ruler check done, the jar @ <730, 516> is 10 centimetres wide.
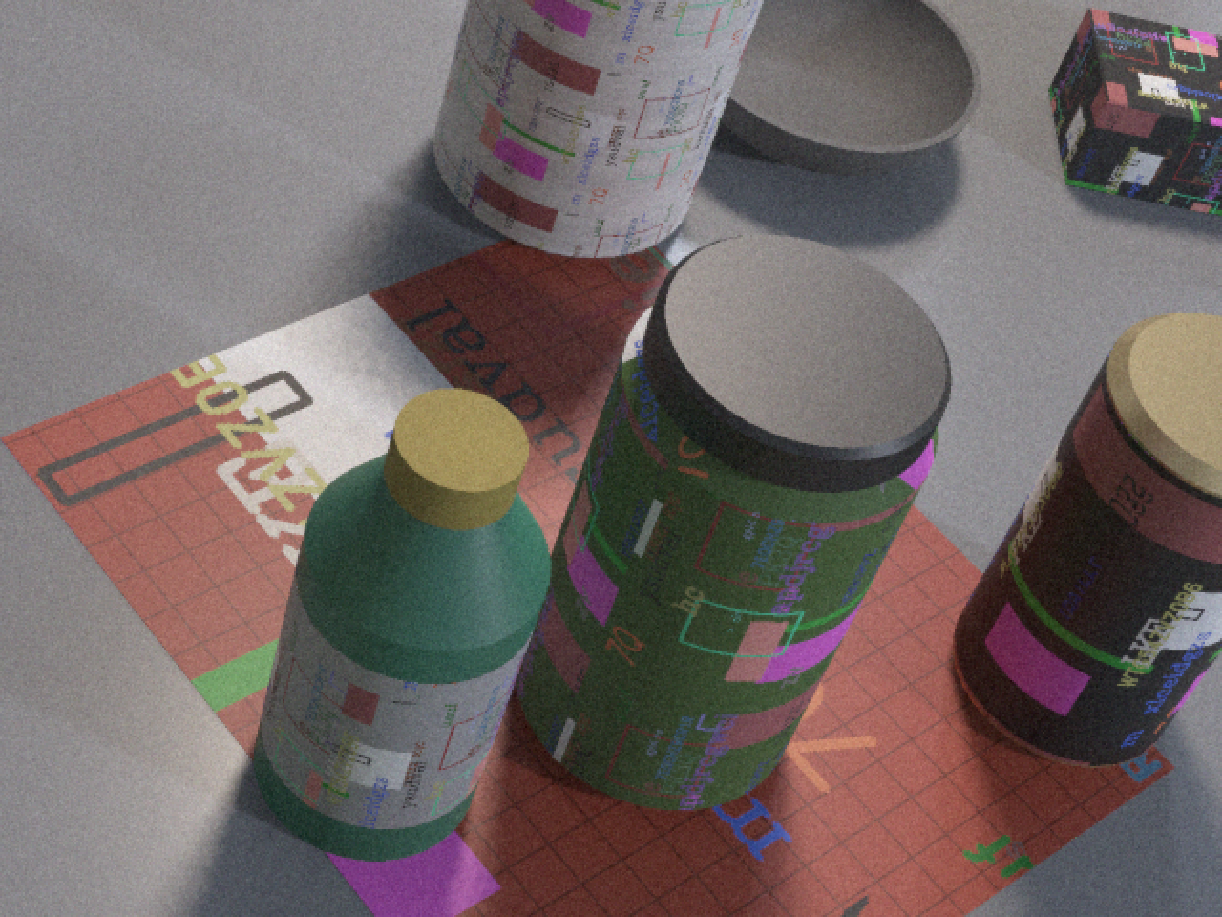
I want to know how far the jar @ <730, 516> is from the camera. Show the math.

Actual span ≈ 10.0 cm (your figure)
Edges: (587, 453), (865, 592)
Span in the image = √((865 − 587)² + (592 − 453)²) = 311 px
Focal length ≈ 2380 px
Distance from the camera = focal length × actual span / span in the image = 2380 × 10.0 / 311 = 76.5 cm
